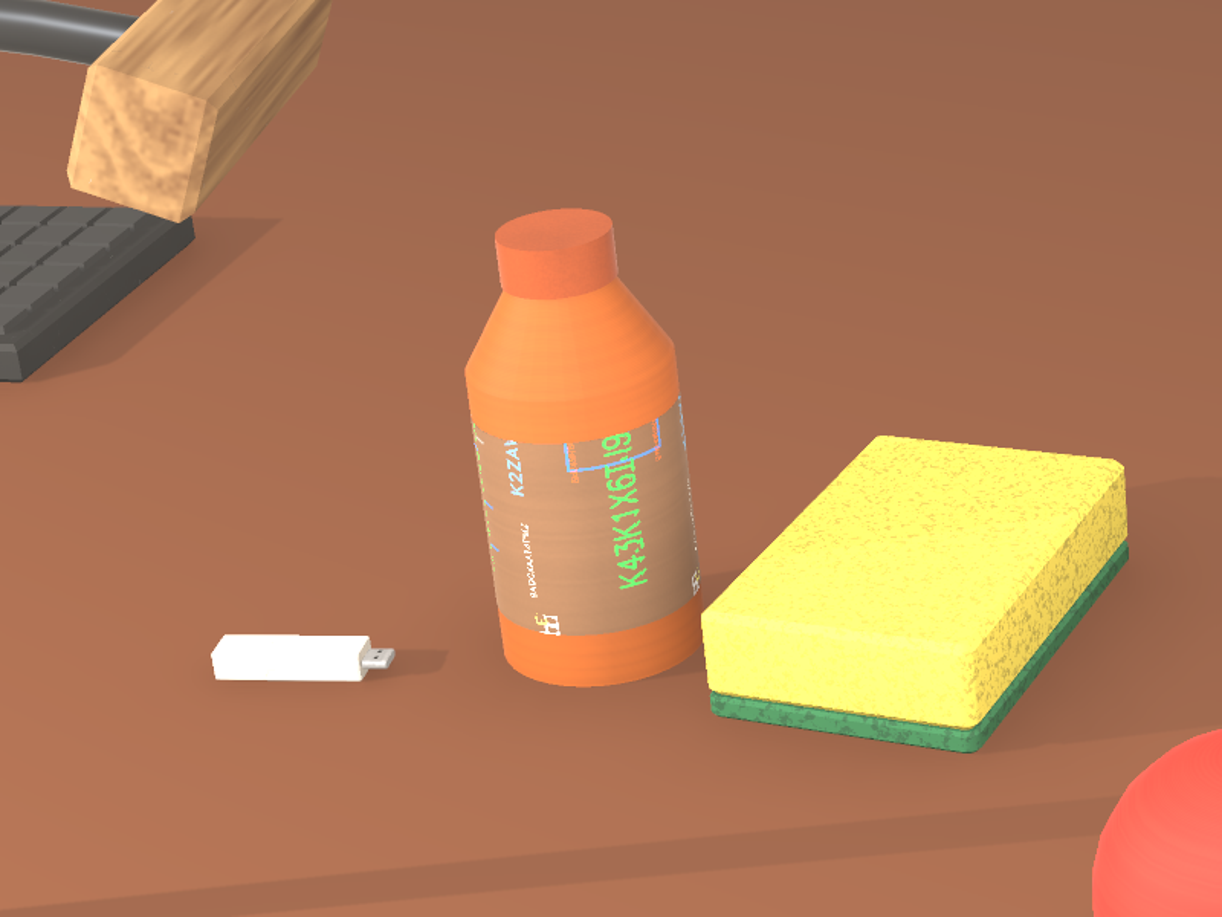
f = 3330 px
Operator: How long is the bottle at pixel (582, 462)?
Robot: It's about 123 mm long.
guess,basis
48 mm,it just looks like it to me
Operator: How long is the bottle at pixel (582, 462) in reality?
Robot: close to 123 mm
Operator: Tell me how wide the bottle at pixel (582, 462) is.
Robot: My estimate is 53 mm.
